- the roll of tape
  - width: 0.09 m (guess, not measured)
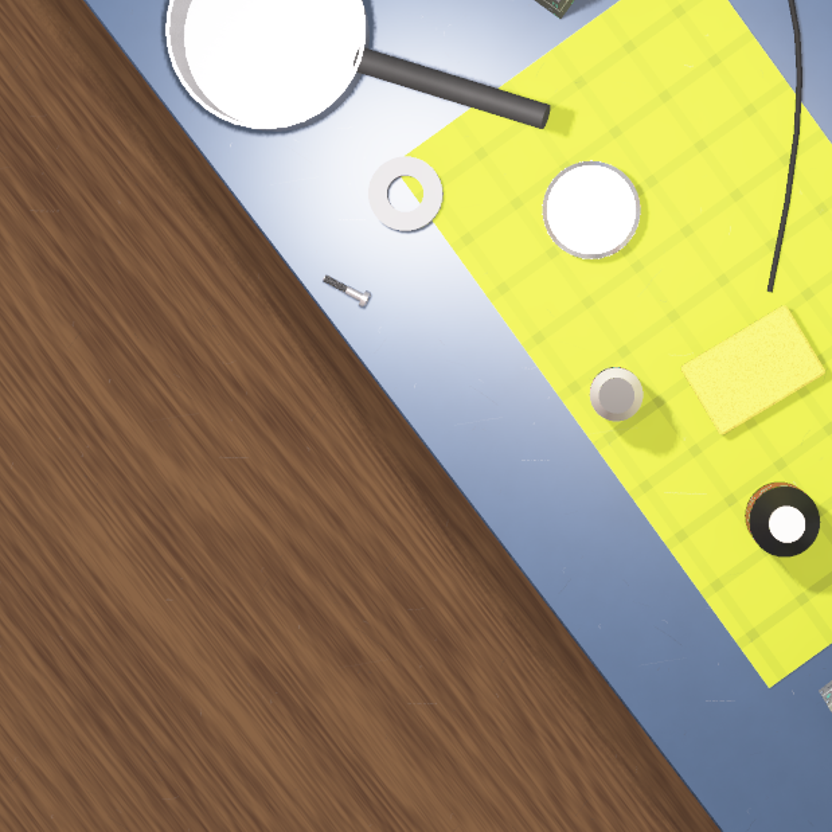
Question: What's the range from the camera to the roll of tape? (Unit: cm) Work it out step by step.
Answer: Physical size ≈ 6.3 cm
Opposite edges: (379, 219), (431, 168)
Apparent size = √((431 − 379)² + (219 − 168)²) = 73 px
Focal length ≈ 3680 px
Distance = focal length × physical size / apparent size = 3680 × 6.3 / 73 = 317.6 cm
